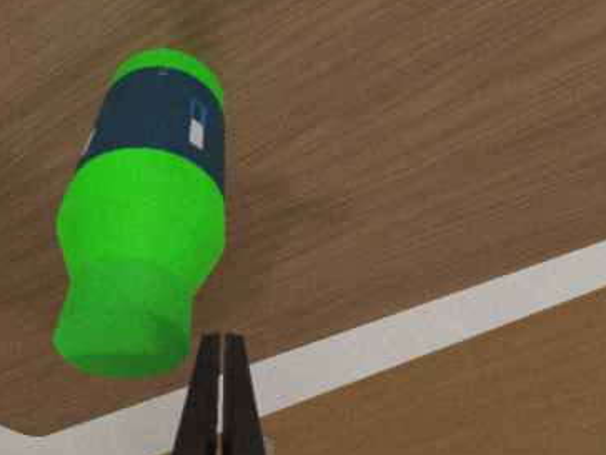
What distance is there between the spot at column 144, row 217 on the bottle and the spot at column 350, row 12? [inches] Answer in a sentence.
The 3D distance between the spot at column 144, row 217 on the bottle and the spot at column 350, row 12 comes to 4.4 inches.
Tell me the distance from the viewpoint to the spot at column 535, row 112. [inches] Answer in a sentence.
The spot at column 535, row 112 is at a depth of 8.2 inches.
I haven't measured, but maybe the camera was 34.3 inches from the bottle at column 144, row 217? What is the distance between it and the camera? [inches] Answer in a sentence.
The bottle at column 144, row 217 has a depth from the camera of 4.1 inches.
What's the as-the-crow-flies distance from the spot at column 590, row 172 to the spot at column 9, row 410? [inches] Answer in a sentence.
The spot at column 590, row 172 and the spot at column 9, row 410 are 16.6 inches apart.
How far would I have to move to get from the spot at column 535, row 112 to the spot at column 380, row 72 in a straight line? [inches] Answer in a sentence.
The segment joining the spot at column 535, row 112 and the spot at column 380, row 72 has a length of 3 inches.
